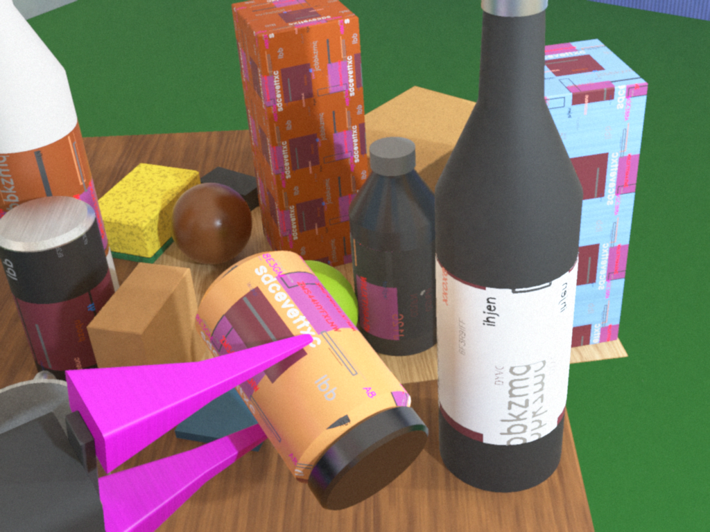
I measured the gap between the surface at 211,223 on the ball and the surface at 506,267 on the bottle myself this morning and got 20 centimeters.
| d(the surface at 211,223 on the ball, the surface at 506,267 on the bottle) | 20 centimeters |
